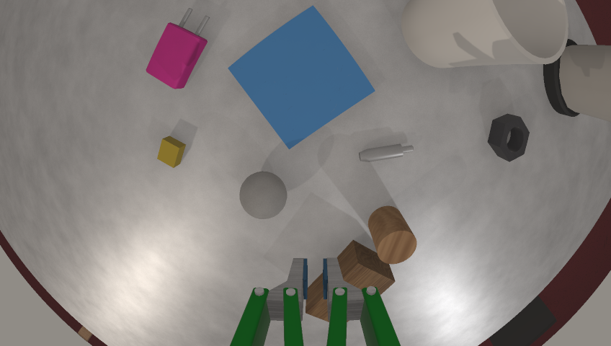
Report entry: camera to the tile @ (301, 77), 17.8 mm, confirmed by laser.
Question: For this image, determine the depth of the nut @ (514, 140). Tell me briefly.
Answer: Roughly 18.3cm from the viewpoint.

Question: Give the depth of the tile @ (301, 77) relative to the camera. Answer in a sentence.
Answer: It looks closer to 17.8cm, so I'd double-check that 17.8 mm.

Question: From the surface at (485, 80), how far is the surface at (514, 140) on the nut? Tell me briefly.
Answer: approx 6.9cm

